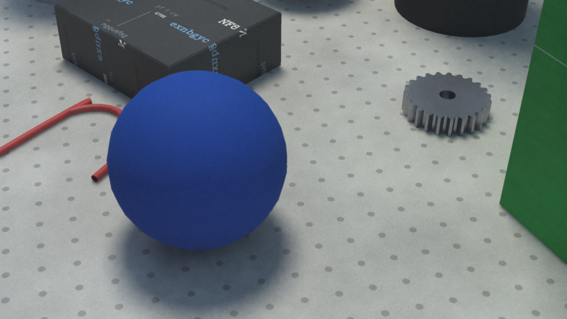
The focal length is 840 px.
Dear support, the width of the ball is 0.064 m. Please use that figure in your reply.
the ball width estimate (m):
0.064
